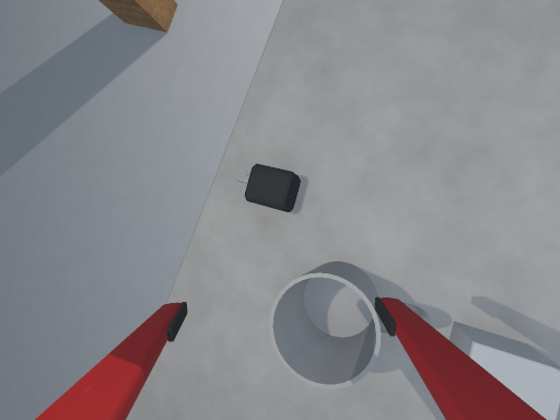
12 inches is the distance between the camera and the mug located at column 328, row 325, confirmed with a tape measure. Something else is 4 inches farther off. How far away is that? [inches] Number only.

16

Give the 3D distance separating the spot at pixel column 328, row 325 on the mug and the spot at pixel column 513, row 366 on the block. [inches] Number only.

5.9

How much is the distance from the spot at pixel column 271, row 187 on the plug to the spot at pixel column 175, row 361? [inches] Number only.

9.8

